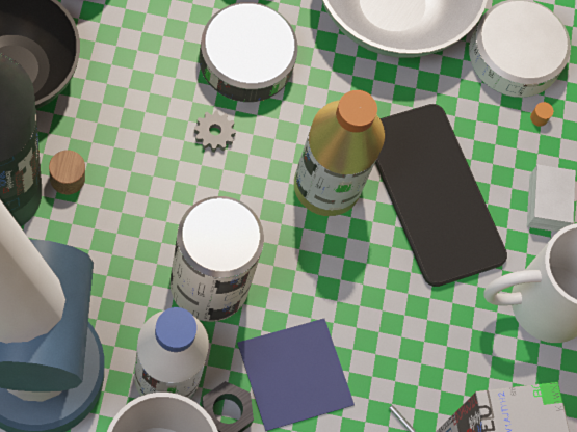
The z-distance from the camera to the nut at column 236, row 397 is 116.5 centimeters.
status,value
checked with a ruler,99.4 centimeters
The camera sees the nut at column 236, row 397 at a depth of 99.4 centimeters.
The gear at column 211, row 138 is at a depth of 106.9 centimeters.
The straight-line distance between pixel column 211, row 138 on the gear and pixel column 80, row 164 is 10.1 centimeters.
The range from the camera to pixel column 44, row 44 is 108 centimeters.
